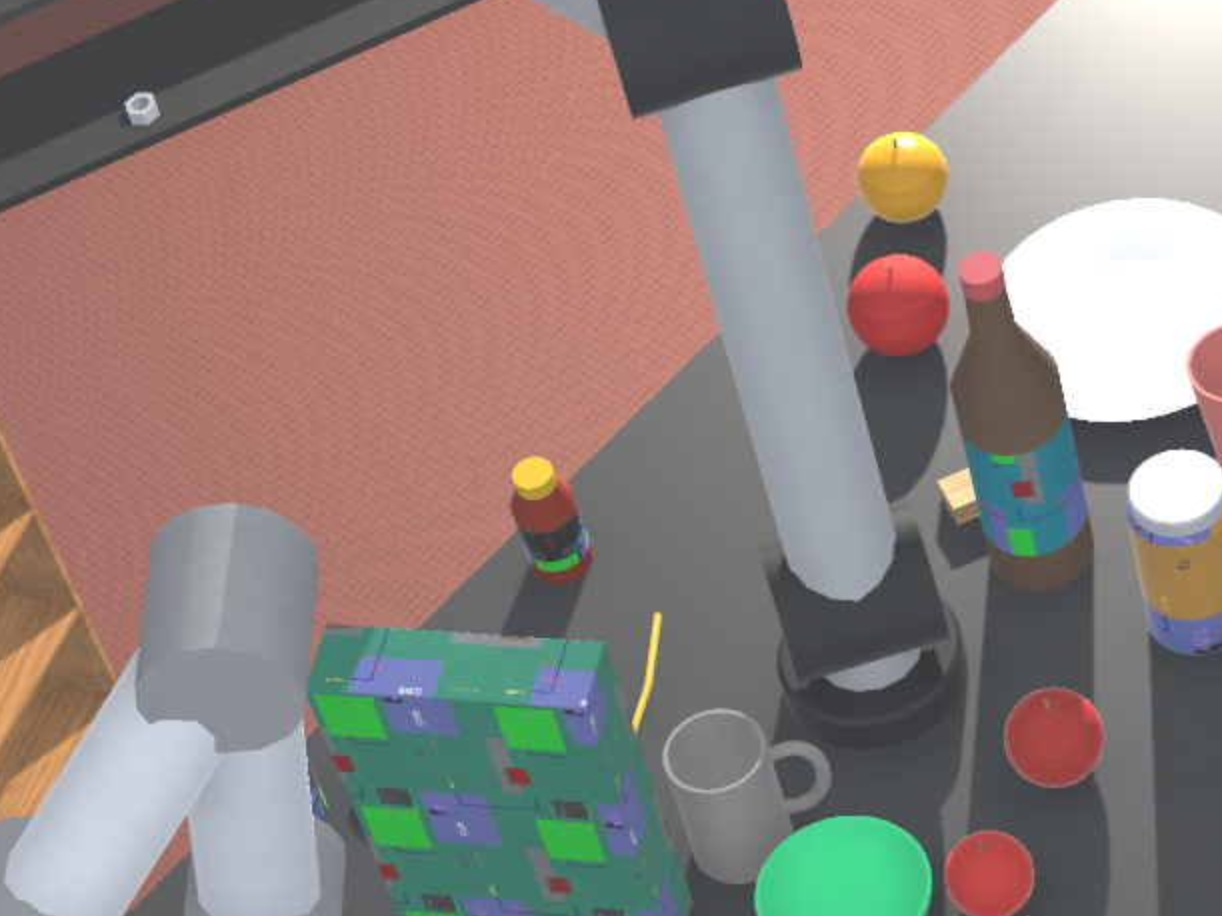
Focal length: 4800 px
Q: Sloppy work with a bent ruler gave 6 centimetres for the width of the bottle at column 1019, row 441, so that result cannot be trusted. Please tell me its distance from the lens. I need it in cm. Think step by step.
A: True span ≈ 7.6 cm
Edges: (960, 432), (1067, 408)
Apparent span = √((1067 − 960)² + (432 − 408)²) = 110 px
Distance from the camera = focal length × true span ÷ apparent span = 4800 × 7.6 ÷ 110 = 331.6 cm
